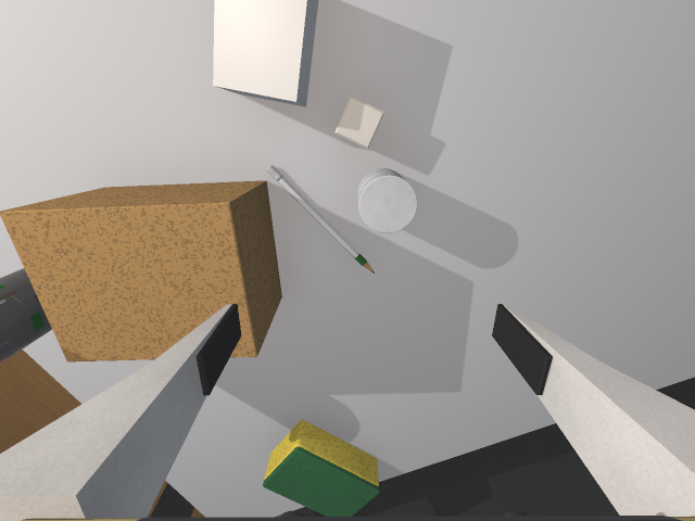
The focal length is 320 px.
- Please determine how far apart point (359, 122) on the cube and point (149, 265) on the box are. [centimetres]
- Approximately 16.9 centimeters.
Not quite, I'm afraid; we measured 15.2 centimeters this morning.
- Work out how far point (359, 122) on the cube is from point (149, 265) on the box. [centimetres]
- 15.2 centimeters.
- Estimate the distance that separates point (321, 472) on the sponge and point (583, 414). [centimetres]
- Approximately 29.8 centimeters.
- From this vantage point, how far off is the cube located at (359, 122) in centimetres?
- Approximately 20.3 centimeters.
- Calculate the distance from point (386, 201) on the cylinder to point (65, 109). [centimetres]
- Approximately 23.4 centimeters.
